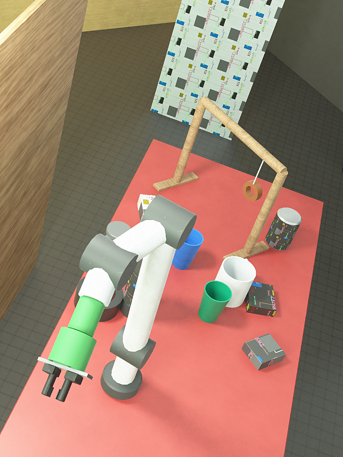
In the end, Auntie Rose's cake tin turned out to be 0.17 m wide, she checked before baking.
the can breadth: 0.07 m.
